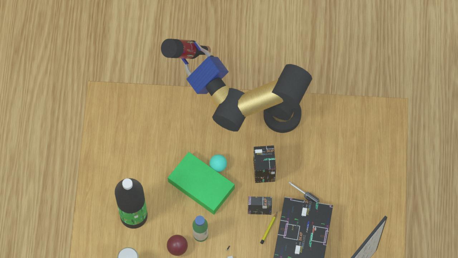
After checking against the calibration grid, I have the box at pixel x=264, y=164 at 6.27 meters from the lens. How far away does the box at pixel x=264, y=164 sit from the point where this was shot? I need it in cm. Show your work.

Depth: about 627.0 cm (from the question)
No estimate is needed, so the answer is 627.0 cm.
